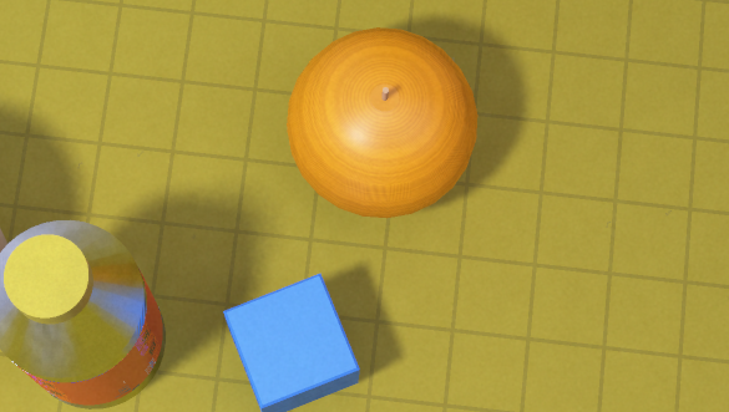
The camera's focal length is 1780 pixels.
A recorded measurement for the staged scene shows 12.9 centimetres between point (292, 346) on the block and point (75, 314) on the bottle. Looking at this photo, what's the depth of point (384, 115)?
79.5 centimetres

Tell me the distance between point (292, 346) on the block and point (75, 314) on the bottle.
12.9 centimetres

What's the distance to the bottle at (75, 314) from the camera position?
70.8 centimetres

